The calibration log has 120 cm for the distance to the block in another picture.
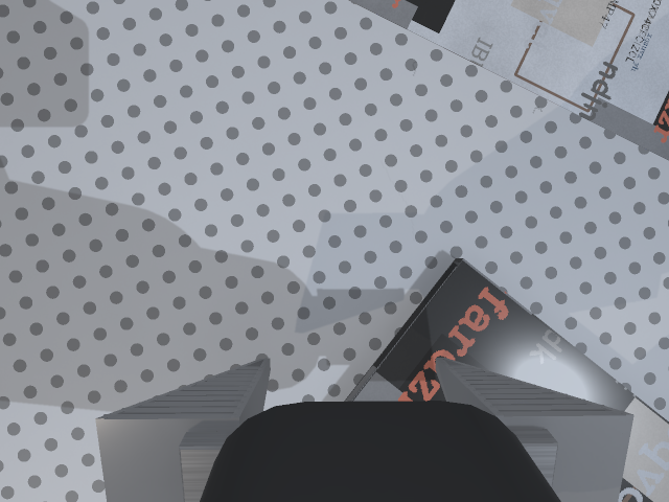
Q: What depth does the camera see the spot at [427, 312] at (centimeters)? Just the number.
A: 15.7
